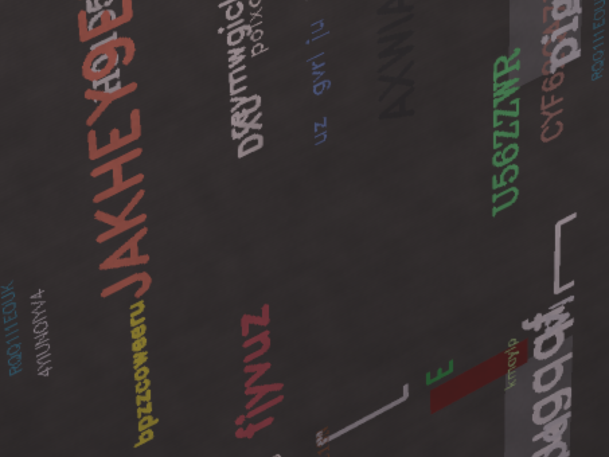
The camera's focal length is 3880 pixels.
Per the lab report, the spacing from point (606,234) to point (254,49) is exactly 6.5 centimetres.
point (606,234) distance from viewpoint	41.3 centimetres
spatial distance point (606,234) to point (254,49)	6.5 centimetres
